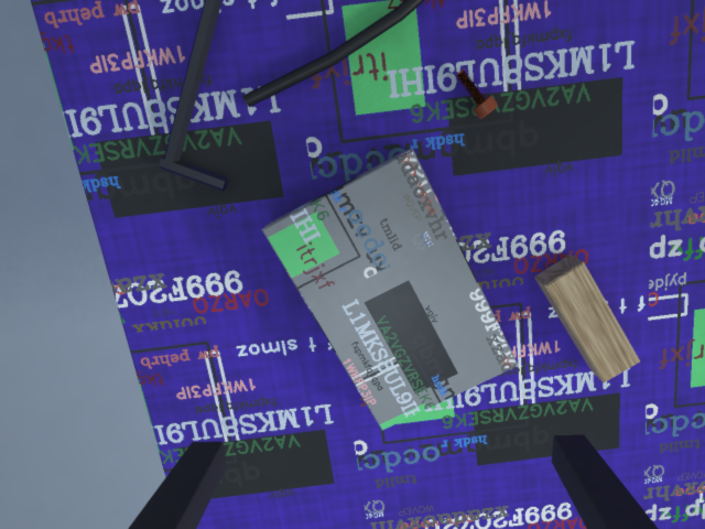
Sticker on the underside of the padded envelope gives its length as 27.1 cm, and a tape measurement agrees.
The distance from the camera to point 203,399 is 28.9 cm.
